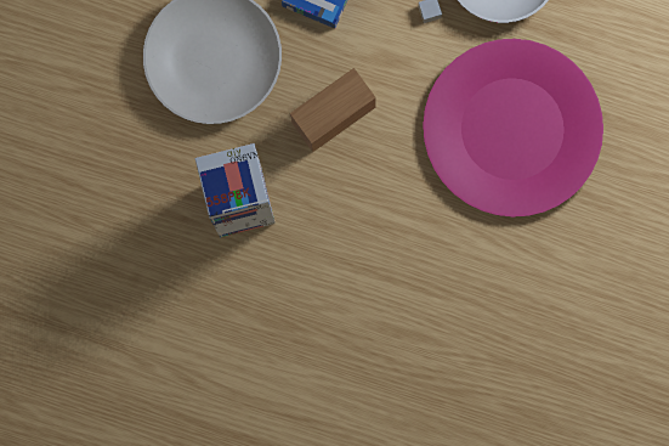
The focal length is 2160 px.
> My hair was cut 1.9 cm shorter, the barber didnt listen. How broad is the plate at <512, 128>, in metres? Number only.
0.22
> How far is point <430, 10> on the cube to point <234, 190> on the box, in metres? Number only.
0.37
